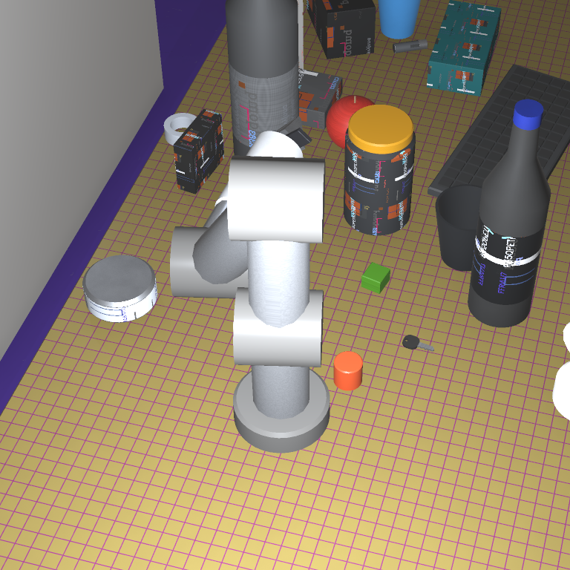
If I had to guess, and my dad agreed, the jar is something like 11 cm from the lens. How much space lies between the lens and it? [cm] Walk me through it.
Physical span ≈ 8.3 cm
Edges: (344, 169), (413, 171)
Span in the image = √((413 − 344)² + (171 − 169)²) = 69 px
Focal length ≈ 1300 px
Distance = focal length × physical span ÷ span in the image = 1300 × 8.3 ÷ 69 = 156.4 cm
